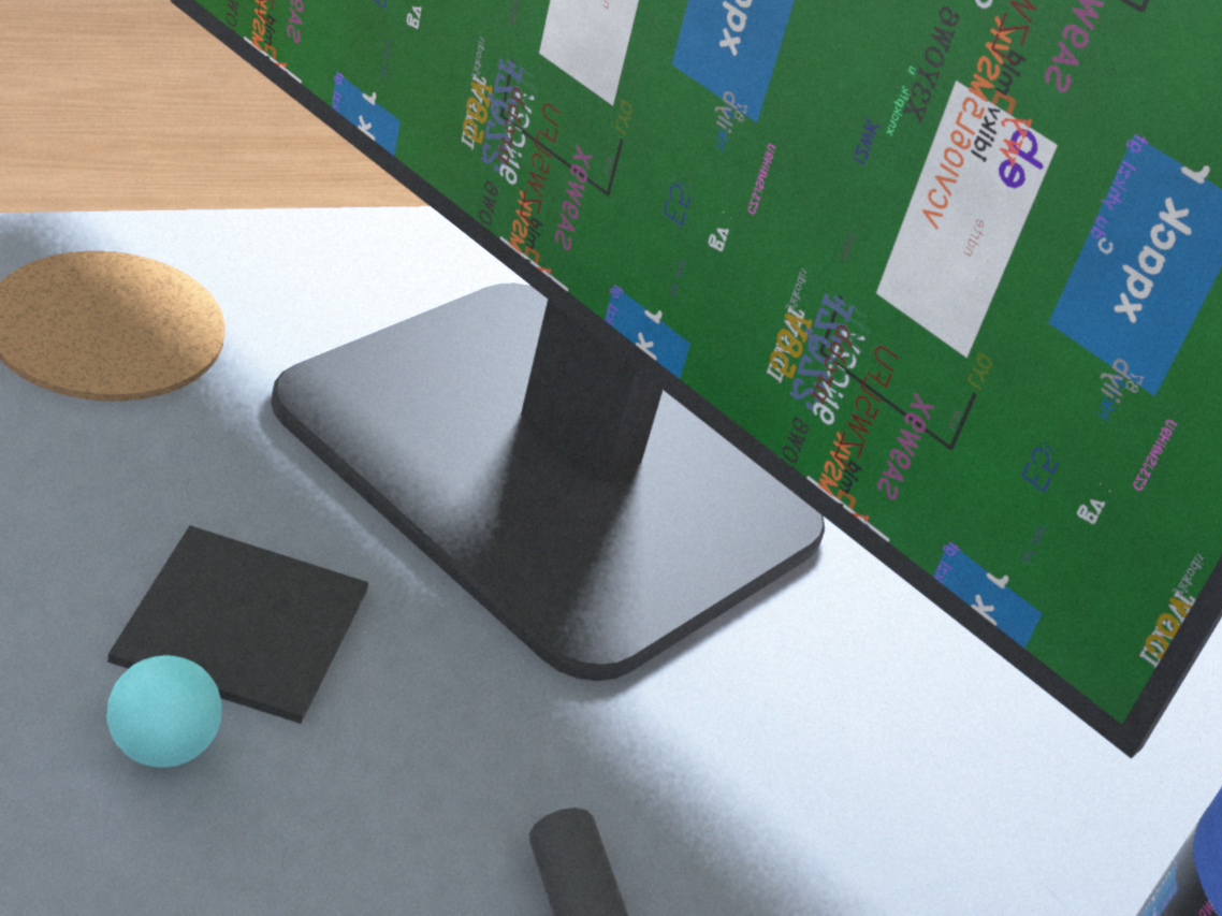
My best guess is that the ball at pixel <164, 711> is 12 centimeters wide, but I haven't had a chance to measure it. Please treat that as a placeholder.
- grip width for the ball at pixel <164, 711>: 3.9 centimeters
